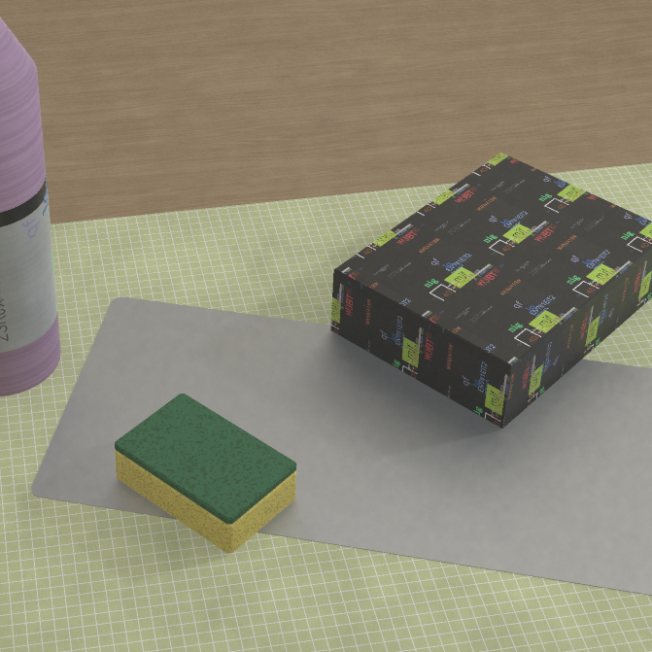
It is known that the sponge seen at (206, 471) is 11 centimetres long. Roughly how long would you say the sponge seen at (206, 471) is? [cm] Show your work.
Physical span: about 11.0 cm (from the question)
There's nothing to calculate: the length is 11.0 cm.
